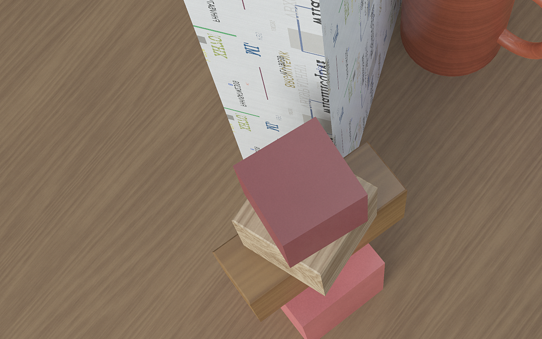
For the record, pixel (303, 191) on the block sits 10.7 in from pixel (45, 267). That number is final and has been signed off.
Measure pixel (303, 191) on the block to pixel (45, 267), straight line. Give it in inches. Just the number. 10.7
